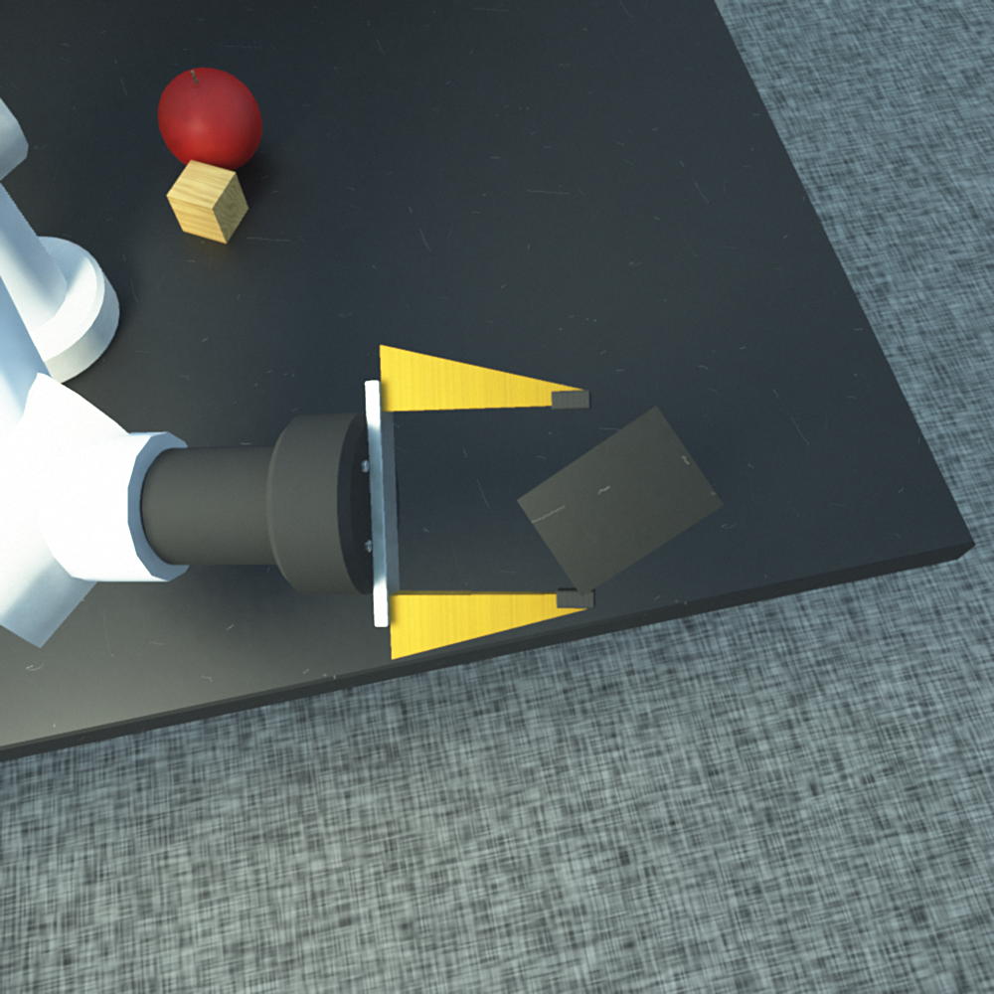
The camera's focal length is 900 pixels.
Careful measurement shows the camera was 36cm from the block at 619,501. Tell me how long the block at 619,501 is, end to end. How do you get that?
Distance from the camera = 36.0 cm (as stated)
Edges: (550, 549), (690, 455)
Span in the image = √((690 − 550)² + (549 − 455)²) = 169 px
Physical span = distance from the camera × span in the image ÷ focal length = 36.0 × 169 ÷ 900 = 6.8 cm
